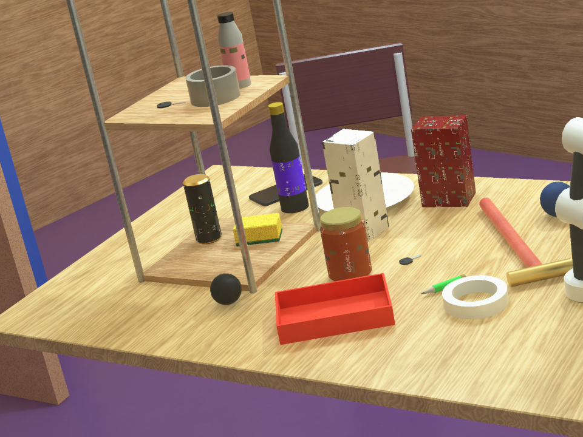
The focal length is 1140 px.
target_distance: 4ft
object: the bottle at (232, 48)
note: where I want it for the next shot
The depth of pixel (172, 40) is 7ft.
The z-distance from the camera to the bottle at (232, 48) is 7ft.
